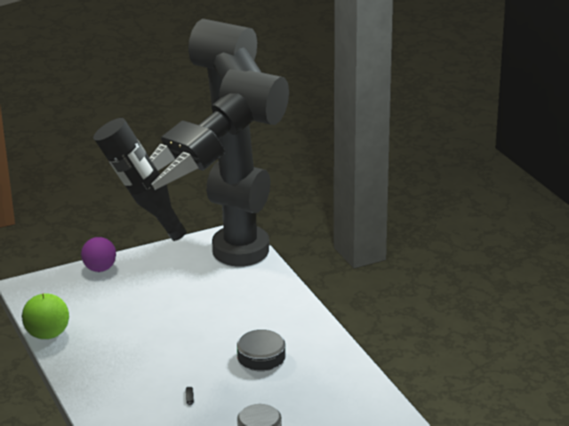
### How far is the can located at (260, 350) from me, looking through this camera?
8.2 feet

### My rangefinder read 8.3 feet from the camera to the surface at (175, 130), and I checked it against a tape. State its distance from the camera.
8.3 feet

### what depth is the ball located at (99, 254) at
9.1 feet

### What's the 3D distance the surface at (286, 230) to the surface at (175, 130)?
6 feet

